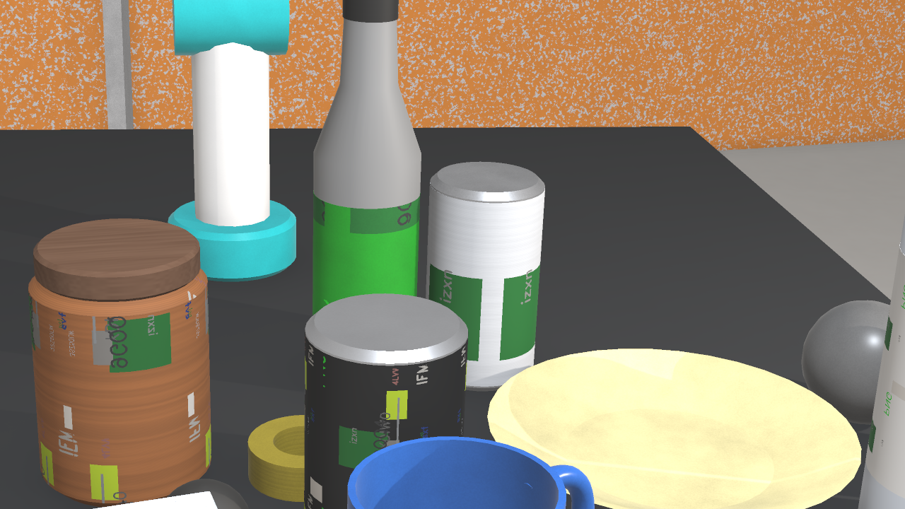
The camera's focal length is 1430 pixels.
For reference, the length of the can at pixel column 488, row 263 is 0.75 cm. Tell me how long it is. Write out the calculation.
0.75 cm can't be right, so I'll go by the picture.
Depth ≈ 83.3 cm
Edges: (480, 390), (488, 161)
Apparent size = √((488 - 480)² + (390 - 161)²) = 229 px
Physical size = depth × apparent size / focal length = 83.3 × 229 / 1430 = 13.3 cm
